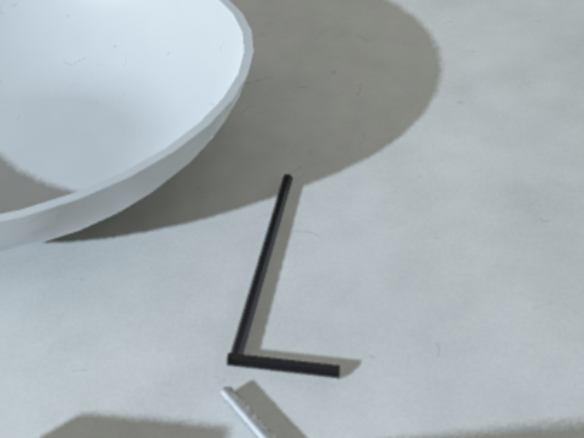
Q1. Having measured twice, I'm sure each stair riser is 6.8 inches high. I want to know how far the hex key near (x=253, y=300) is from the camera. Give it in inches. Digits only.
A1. 8

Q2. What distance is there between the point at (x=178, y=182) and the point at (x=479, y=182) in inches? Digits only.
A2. 3.7

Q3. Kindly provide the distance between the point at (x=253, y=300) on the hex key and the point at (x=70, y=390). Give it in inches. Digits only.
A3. 2

